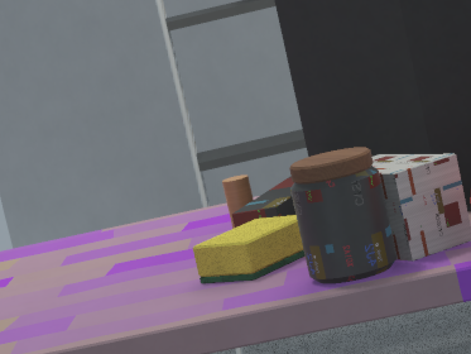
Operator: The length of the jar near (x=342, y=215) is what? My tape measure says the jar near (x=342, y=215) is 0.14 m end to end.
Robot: I'll go with the given 0.14 m.
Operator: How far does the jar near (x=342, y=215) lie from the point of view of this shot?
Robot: The camera is 2.09 m from the jar near (x=342, y=215).
